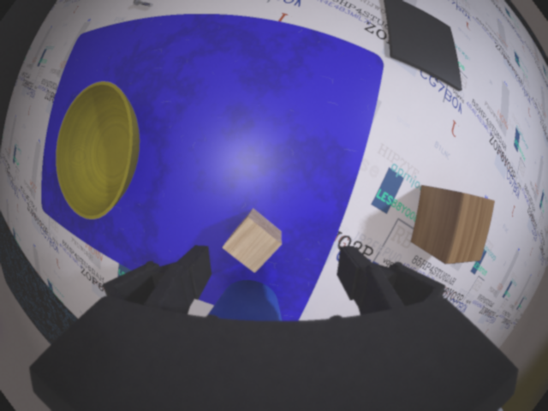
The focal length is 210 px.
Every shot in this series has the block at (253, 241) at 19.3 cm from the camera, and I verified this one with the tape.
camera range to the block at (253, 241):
19.3 cm
